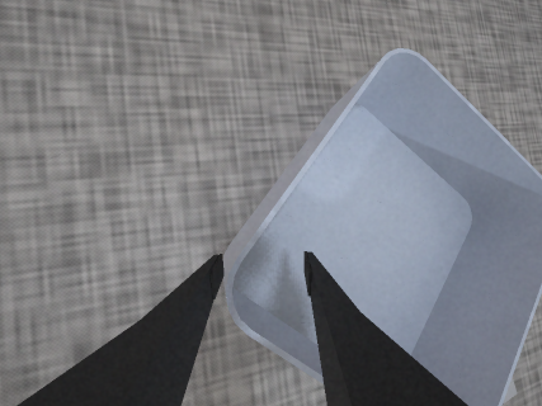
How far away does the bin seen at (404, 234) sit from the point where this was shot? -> approximately 25.5 centimetres
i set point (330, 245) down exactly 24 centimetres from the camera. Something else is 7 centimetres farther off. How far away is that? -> 31 centimetres
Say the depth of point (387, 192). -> approximately 25.8 centimetres
